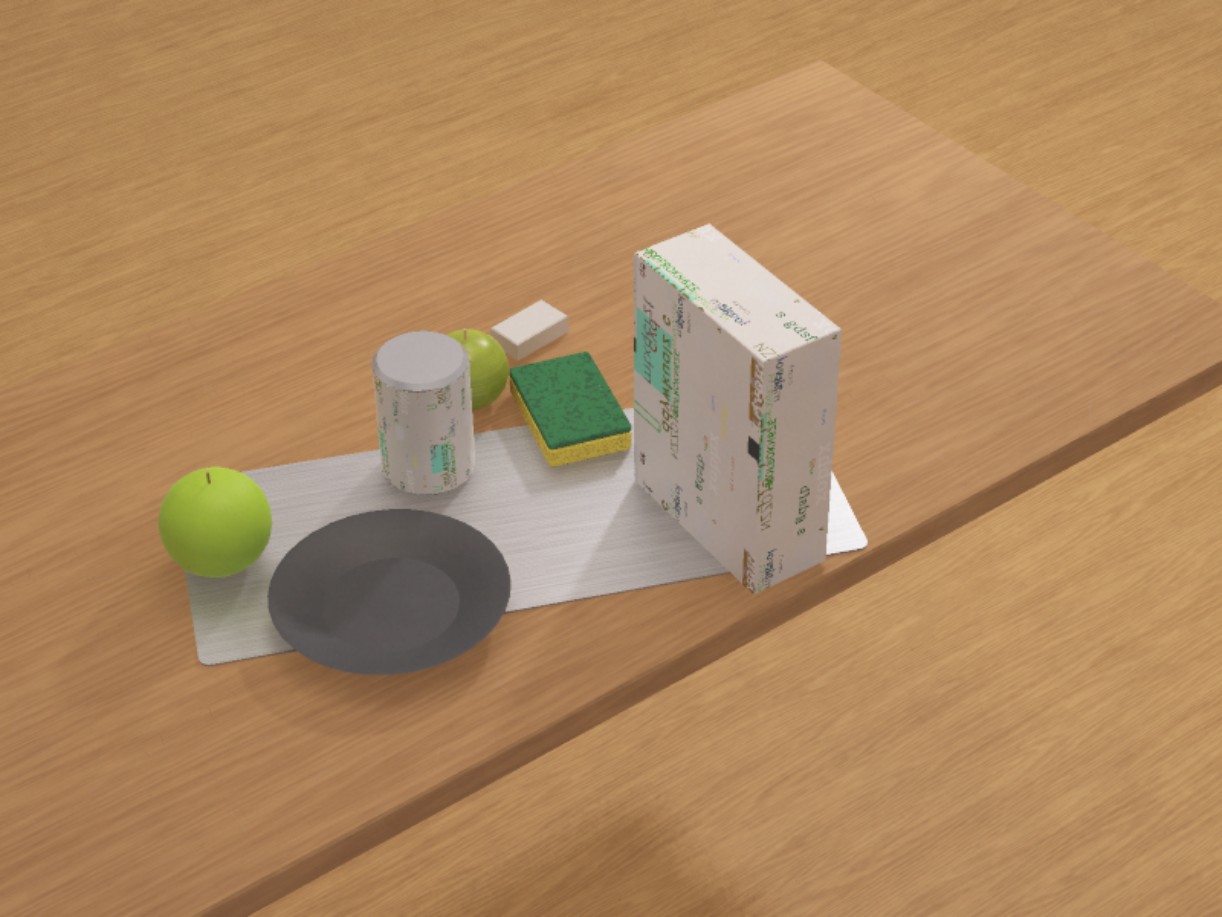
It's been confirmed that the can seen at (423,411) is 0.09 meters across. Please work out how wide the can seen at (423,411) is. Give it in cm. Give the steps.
Physical span = 9.0 cm (your figure)
There's nothing to calculate: the width is 9.0 cm.
